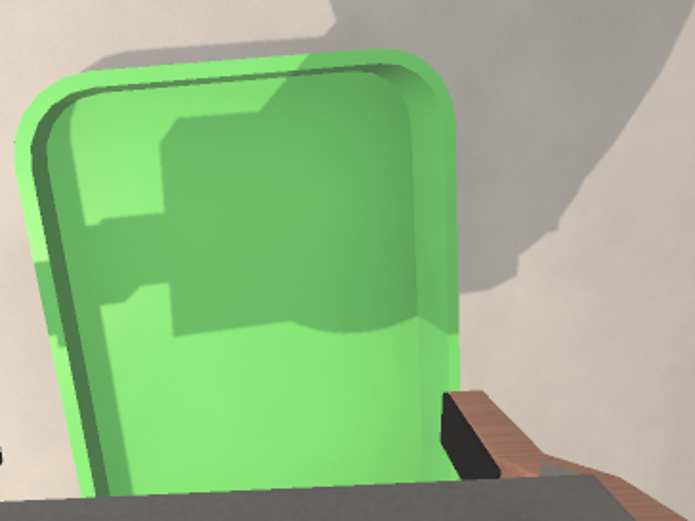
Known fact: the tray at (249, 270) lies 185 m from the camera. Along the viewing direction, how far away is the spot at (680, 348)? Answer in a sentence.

I'd estimate 264 mm.

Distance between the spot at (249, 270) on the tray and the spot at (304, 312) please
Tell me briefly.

Estimated: 26 mm.

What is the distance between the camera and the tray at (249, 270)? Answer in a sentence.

That 185 m doesn't fit this picture. I'd estimate 185 mm.

